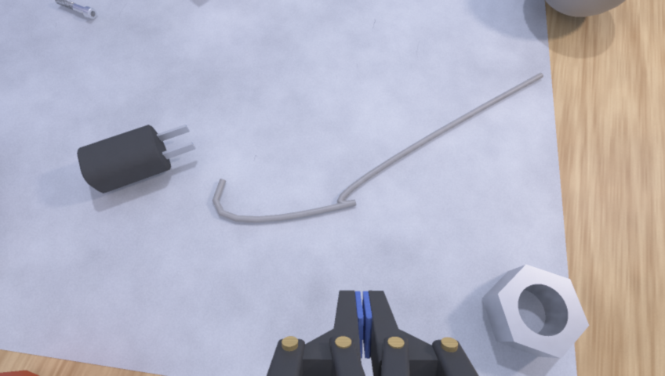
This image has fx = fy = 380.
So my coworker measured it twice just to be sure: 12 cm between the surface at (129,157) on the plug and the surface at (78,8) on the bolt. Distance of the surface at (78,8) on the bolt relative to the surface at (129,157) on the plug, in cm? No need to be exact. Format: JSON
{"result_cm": 12}

